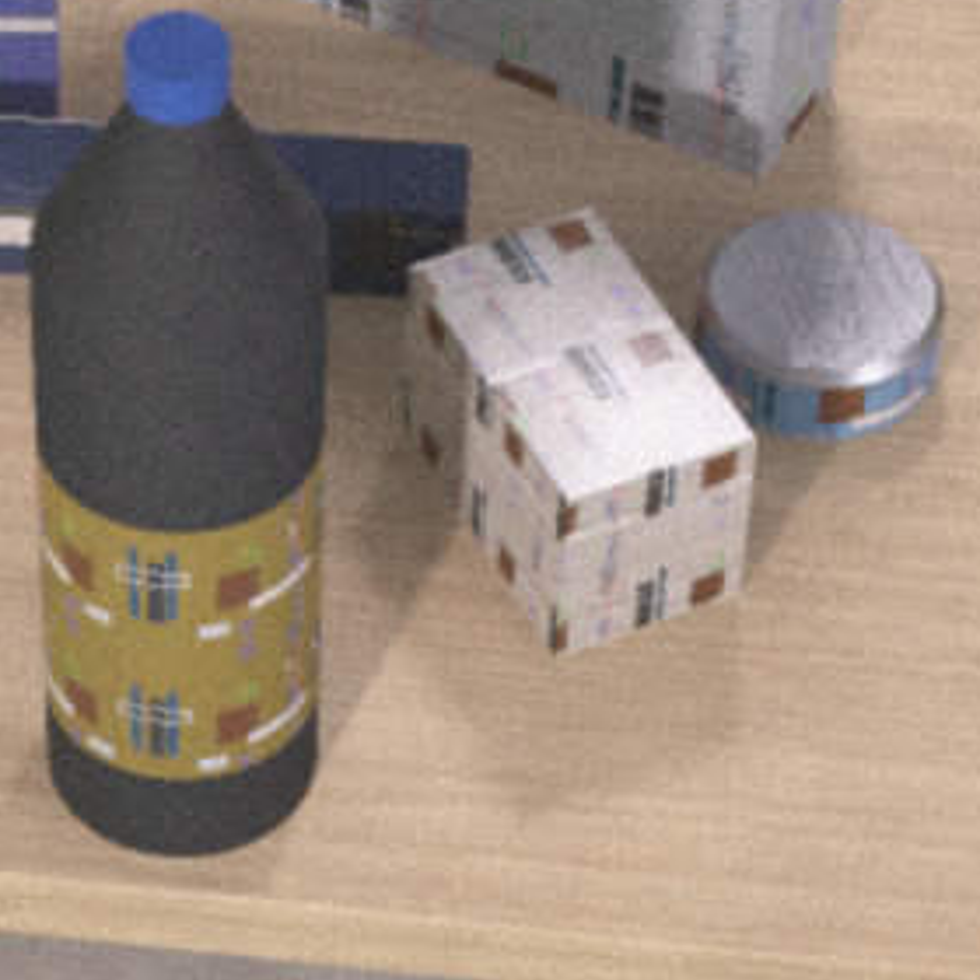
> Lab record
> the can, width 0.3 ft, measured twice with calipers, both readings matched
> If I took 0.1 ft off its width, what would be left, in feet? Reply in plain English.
That would be 0.2 ft.
